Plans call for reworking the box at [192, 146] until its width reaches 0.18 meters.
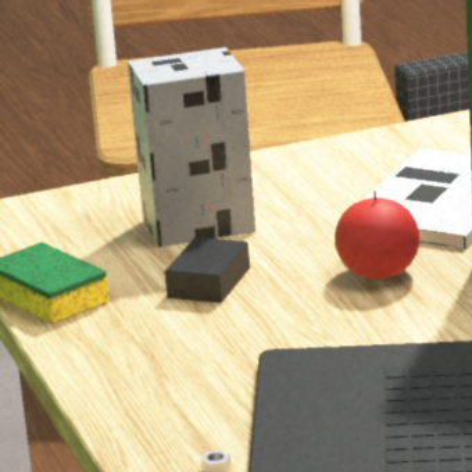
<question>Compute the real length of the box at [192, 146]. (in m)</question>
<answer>0.16</answer>
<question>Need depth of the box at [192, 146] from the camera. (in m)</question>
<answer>2.1</answer>
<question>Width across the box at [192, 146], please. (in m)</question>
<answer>0.1</answer>
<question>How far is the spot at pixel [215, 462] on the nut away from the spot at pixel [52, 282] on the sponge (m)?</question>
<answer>0.32</answer>
